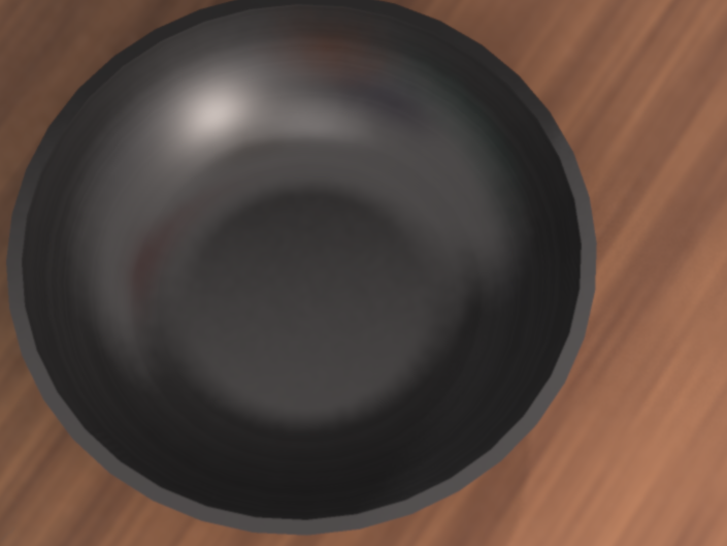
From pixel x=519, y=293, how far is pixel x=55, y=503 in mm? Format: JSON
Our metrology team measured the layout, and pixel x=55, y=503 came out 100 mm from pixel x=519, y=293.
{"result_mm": 100}
